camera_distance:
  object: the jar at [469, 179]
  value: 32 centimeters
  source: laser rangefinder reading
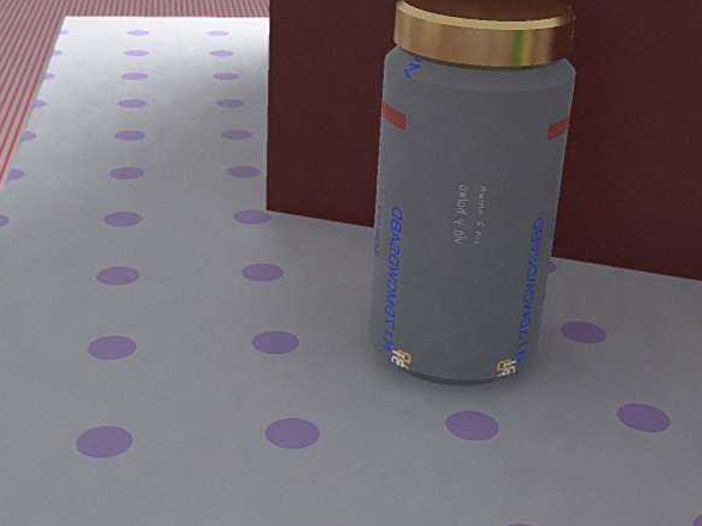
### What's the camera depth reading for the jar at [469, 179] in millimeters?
320 mm

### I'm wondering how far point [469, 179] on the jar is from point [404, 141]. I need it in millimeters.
23 mm

